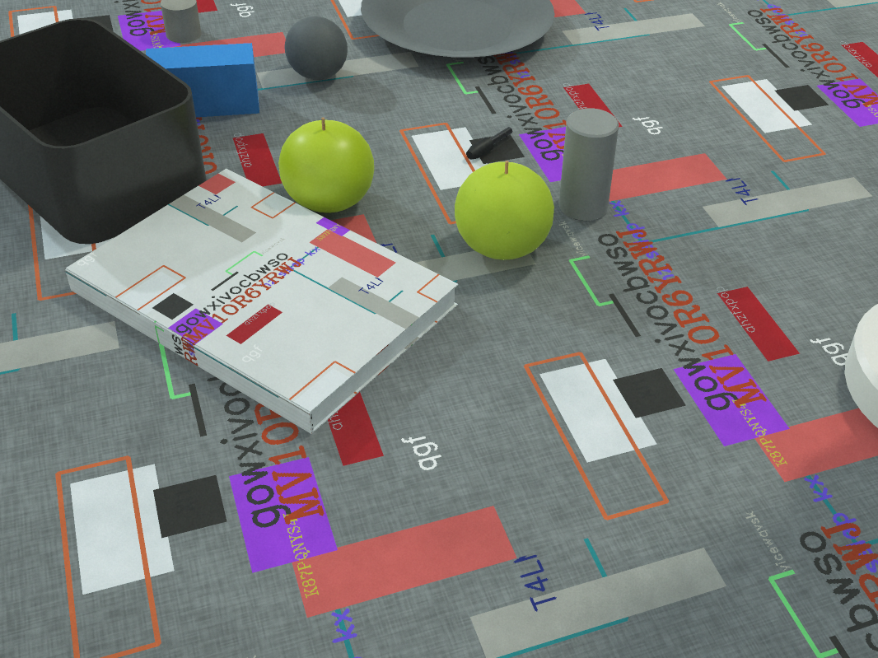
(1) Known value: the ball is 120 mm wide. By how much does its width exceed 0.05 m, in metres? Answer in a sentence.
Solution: That would be 0.07 m.
